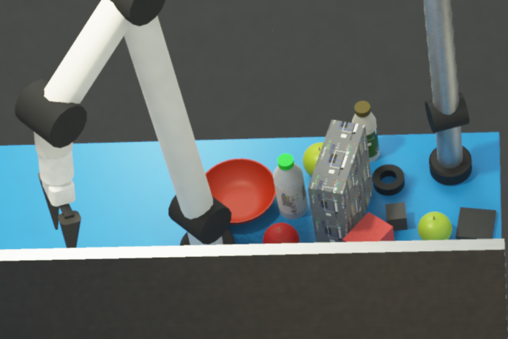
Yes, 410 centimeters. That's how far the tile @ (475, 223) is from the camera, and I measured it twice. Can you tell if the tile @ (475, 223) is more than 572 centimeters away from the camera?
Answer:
No
